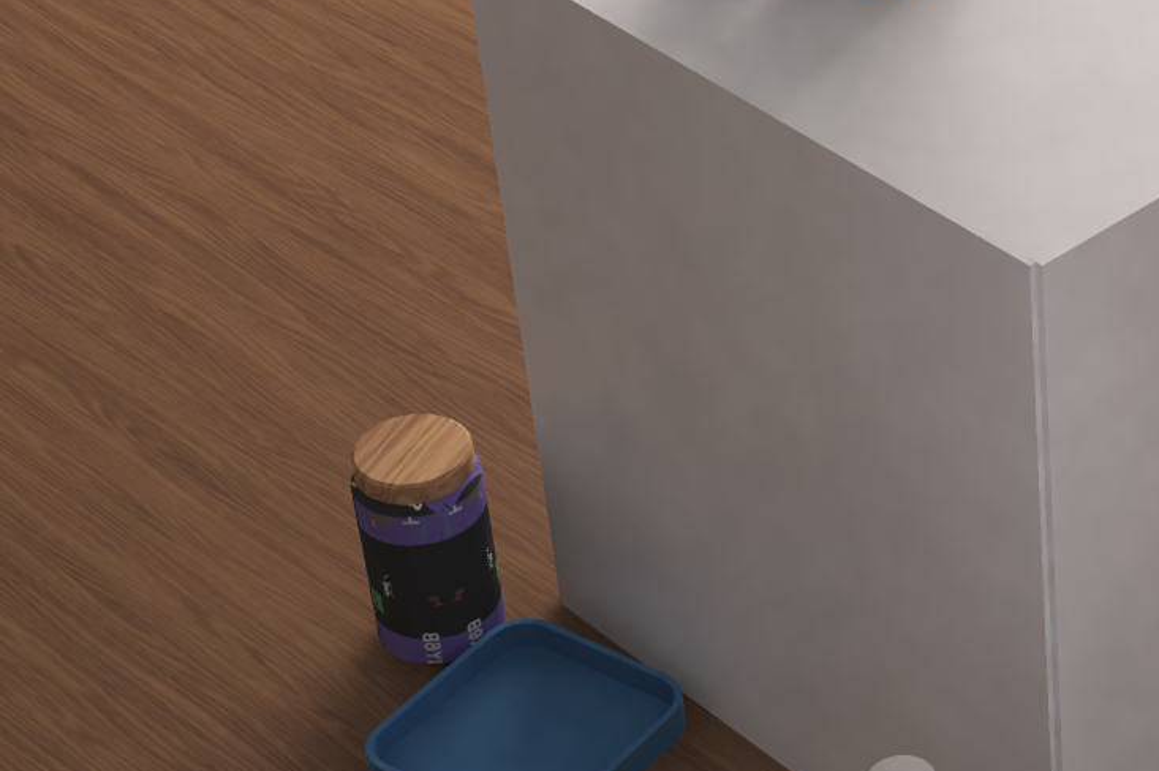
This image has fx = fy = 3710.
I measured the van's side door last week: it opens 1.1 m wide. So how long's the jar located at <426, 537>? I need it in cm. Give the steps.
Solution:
Distance ≈ 210.4 cm
Edge pixels: (406, 416), (446, 663)
Size in pixels = √((446 - 406)² + (663 - 416)²) = 250 px
True size = distance · size in pixels / focal length = 210.4 · 250 / 3710 = 14.2 cm
